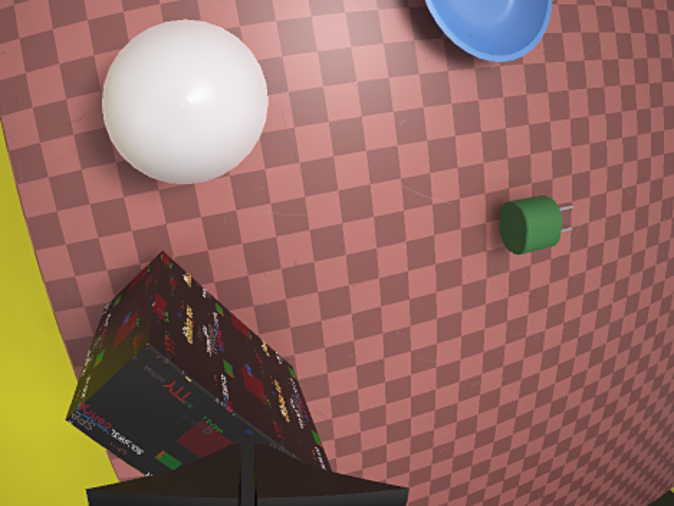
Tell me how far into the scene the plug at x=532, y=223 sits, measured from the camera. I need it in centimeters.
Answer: I'd say 24.2 centimetres.
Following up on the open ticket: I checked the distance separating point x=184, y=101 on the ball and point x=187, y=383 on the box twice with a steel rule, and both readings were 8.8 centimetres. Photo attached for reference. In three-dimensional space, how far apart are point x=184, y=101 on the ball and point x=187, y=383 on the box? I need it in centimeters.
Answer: I get 8.8 centimetres.
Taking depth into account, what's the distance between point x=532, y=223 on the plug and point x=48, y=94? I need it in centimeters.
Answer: I get 24.2 centimetres.
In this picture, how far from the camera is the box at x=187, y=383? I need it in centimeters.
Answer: The depth is 14.2 centimetres.
